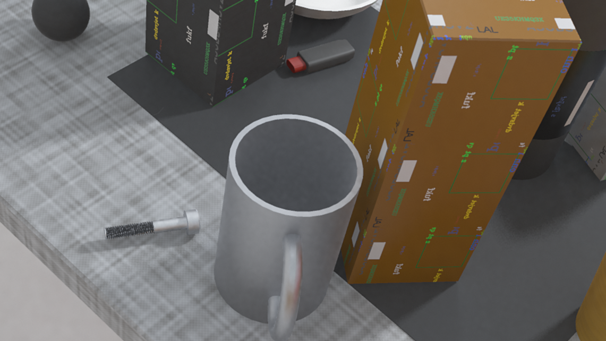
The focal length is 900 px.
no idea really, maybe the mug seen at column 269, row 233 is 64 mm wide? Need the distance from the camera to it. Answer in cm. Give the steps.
True span ≈ 6.5 cm
Endpoints: (222, 207), (341, 244)
Apparent span = √((341 − 222)² + (244 − 207)²) = 125 px
Depth = focal length × true span / apparent span = 900 × 6.5 / 125 = 46.8 cm
